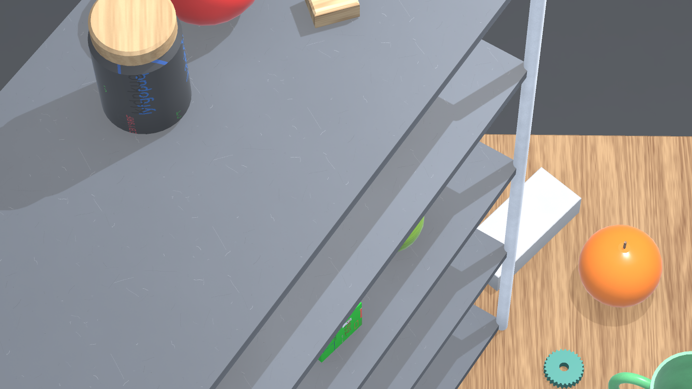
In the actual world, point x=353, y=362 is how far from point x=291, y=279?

0.3 metres

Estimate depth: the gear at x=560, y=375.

1.88 metres

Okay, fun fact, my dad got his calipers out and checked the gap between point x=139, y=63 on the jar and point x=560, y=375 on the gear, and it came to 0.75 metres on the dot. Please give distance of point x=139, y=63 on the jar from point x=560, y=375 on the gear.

0.75 metres

